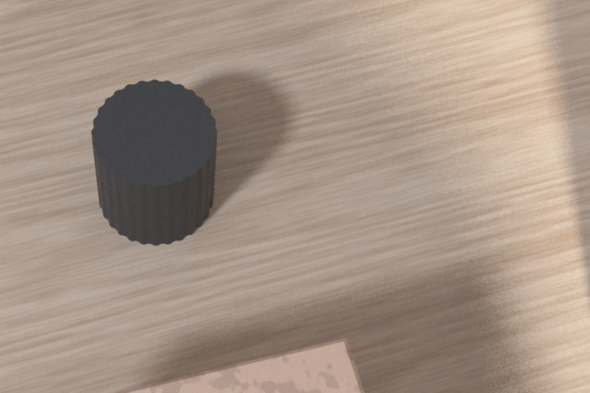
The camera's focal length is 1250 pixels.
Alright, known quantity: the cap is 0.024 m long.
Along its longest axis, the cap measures 0.024 m.
